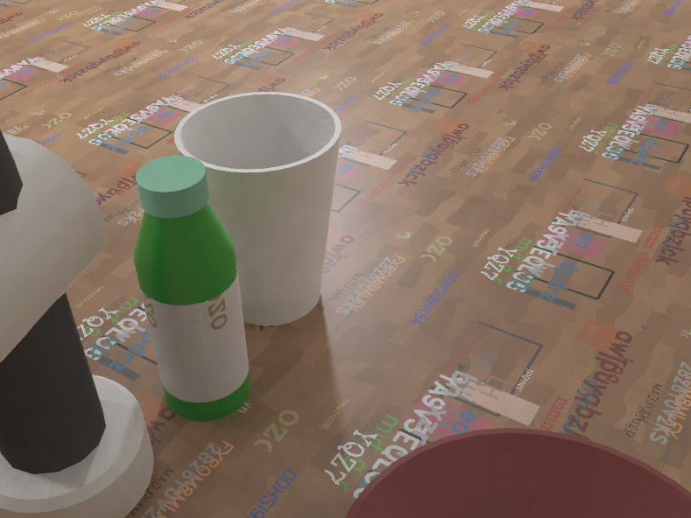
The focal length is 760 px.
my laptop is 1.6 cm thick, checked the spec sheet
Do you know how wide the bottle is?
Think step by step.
Depth ≈ 35.2 cm
Edges: (142, 297), (237, 278)
Span in the image = √((237 - 142)² + (297 - 278)²) = 97 px
True span = depth × span in the image / focal length = 35.2 × 97 / 760 = 4.5 cm
